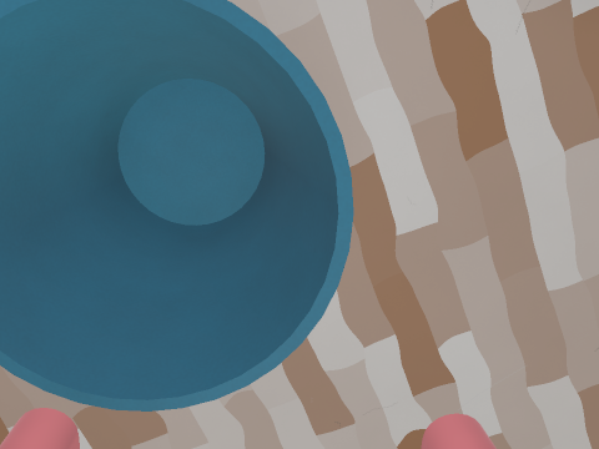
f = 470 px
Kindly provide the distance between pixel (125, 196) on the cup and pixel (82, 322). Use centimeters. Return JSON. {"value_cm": 6.8}
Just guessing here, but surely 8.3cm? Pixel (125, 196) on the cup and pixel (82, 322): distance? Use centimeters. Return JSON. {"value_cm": 6.8}
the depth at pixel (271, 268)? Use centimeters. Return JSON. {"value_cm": 12.9}
